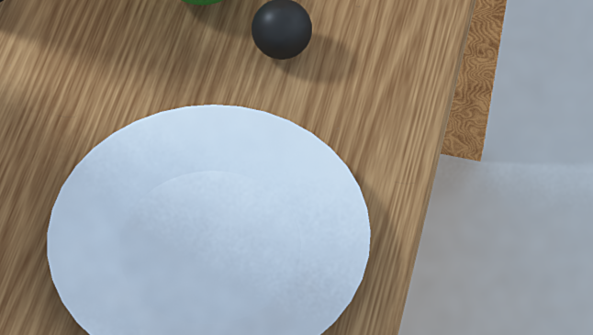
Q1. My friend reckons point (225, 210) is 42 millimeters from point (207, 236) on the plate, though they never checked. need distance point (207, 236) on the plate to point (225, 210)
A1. Approximately 23 millimeters

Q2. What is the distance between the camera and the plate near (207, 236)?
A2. Approximately 1057 millimeters

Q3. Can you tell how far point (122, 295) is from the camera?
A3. Approximately 1027 millimeters

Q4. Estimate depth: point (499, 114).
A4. Approximately 1891 millimeters

